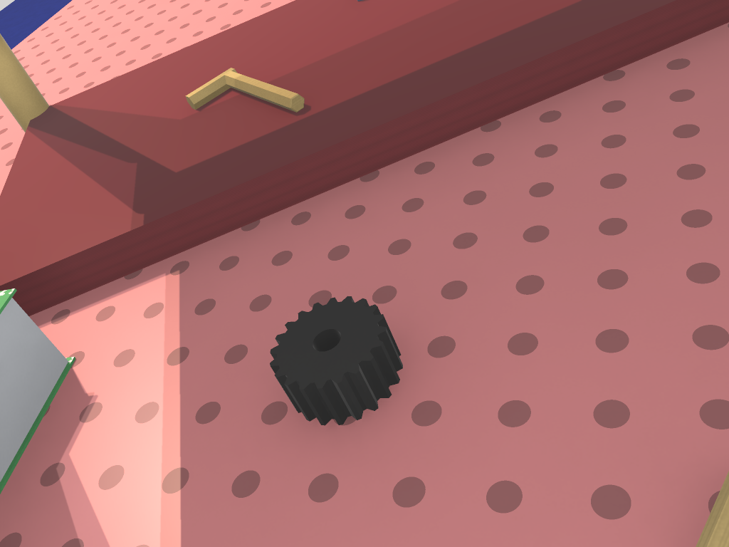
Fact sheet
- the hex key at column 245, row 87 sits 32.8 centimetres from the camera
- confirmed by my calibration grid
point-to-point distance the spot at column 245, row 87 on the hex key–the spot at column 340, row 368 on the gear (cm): 18.7
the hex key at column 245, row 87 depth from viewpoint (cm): 32.8
